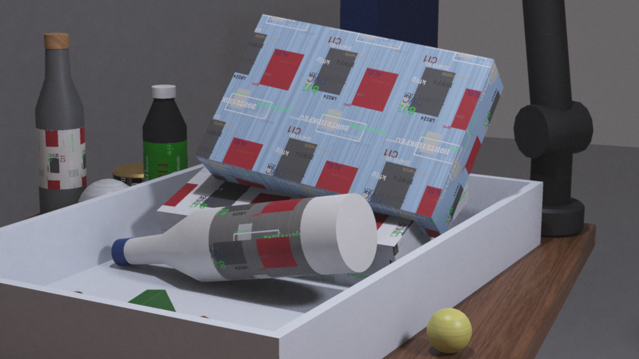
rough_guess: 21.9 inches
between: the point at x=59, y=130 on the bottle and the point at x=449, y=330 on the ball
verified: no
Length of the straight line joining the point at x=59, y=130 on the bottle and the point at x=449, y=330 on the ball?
25.6 inches
